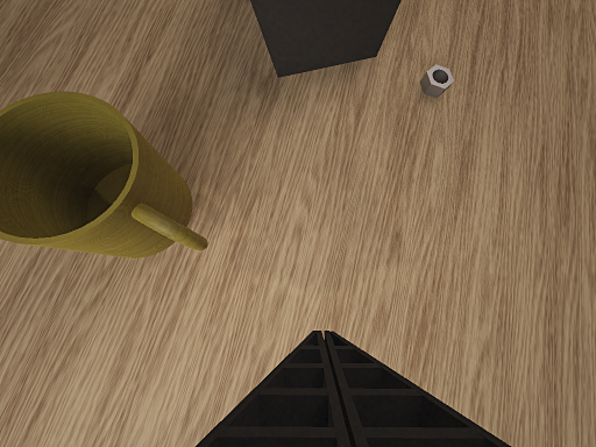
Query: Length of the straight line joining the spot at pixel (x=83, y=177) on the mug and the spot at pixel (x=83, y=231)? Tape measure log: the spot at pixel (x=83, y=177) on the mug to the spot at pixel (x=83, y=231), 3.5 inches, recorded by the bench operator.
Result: 3.5 inches.
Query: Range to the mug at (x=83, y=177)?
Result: Around 6.6 inches.
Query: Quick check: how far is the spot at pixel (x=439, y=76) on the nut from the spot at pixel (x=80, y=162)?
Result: Around 11.5 inches.
